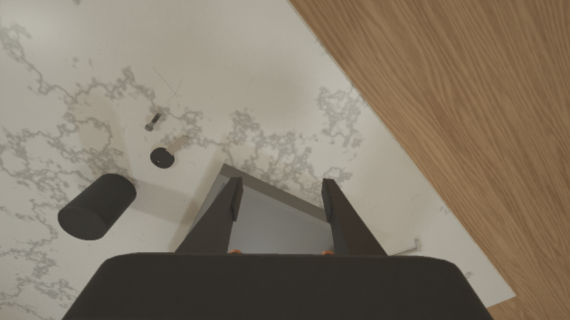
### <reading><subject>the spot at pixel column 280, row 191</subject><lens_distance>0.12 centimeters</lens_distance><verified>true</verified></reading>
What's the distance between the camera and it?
0.12 centimeters can't be right. It looks like about 26.6 centimeters.

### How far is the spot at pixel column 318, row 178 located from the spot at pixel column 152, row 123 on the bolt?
around 16.7 centimeters

